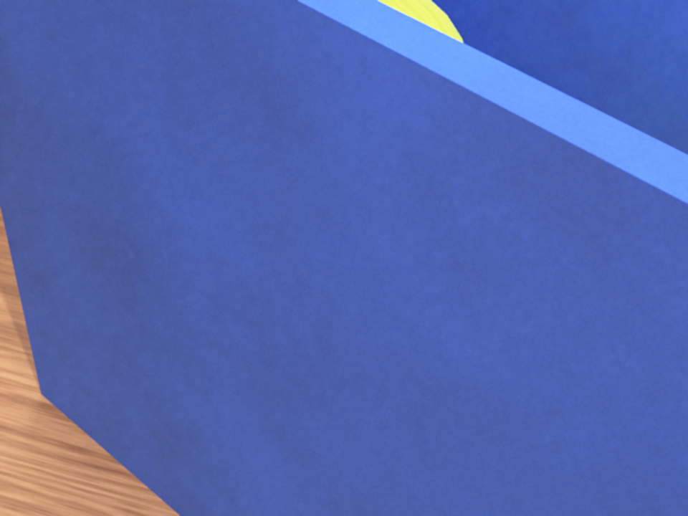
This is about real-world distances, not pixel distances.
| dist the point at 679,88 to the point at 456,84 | 8.4 in |
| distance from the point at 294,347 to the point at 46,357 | 6 in |
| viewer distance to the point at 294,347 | 9.1 in |
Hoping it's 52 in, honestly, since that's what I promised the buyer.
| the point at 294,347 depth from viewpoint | 9.1 in |
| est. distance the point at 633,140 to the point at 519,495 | 3.4 in |
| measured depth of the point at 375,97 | 6.7 in |
